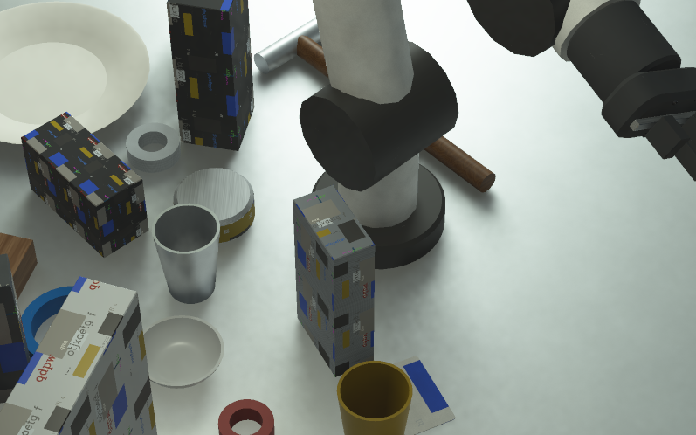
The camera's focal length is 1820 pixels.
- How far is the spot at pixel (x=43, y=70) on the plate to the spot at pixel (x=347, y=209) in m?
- Around 0.54m.
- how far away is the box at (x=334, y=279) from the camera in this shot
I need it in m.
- 1.69m, roughly.
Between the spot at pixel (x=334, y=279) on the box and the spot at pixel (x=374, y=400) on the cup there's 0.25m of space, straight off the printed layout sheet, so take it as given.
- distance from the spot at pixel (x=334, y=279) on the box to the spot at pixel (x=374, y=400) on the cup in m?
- It's 0.25m, as stated.
